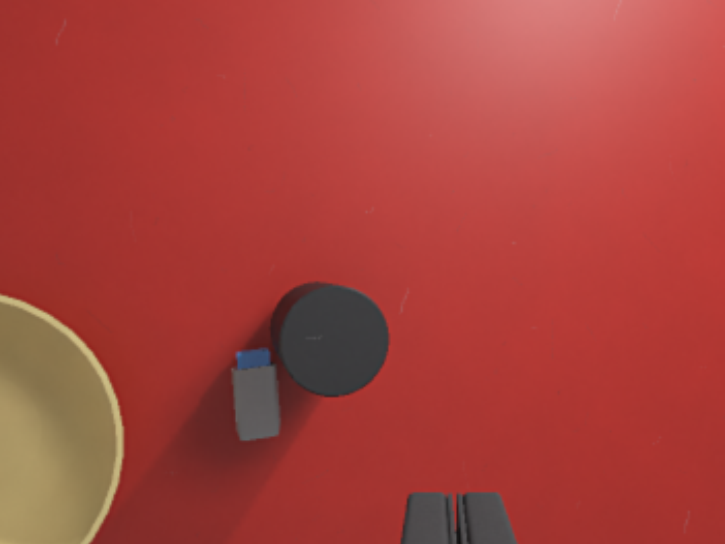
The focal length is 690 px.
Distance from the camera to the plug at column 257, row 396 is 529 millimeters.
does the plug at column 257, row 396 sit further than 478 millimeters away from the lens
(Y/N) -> Y.
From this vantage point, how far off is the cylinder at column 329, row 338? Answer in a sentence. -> The depth is 455 millimeters.
